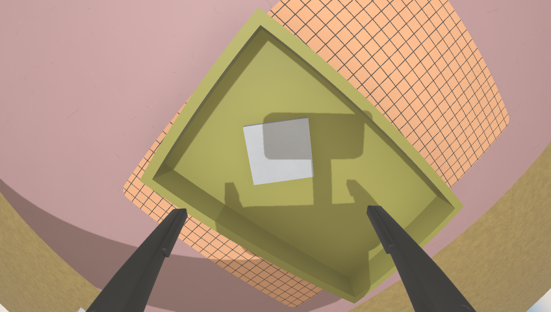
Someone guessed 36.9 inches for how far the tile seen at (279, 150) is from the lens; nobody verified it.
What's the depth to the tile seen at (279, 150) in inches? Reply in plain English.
The range from the camera to the tile seen at (279, 150) is 8.1 inches.
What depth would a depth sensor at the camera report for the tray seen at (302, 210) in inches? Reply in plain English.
The depth of the tray seen at (302, 210) is 9.1 inches.
